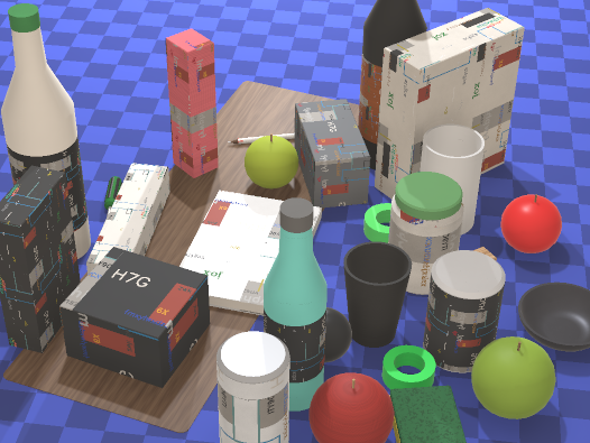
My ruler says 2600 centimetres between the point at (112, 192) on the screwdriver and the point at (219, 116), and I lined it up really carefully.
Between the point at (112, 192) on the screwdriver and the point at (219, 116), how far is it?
About 22.9 centimetres, going by the photo. Is 2600 centimetres a typo?
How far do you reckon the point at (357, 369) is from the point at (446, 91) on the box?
They're about 35.4 centimetres apart.
